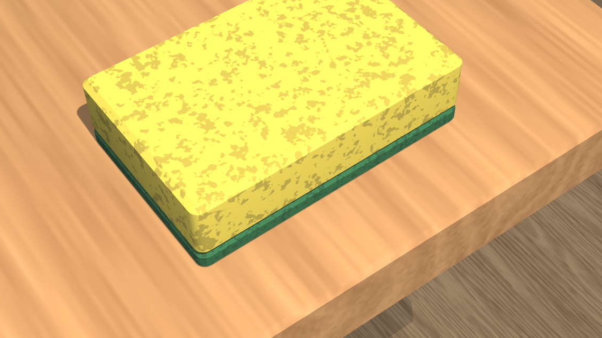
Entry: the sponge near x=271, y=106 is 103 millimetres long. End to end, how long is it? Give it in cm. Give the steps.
True size ≈ 10.3 cm (given)
No estimate is needed, so the answer is 10.3 cm.
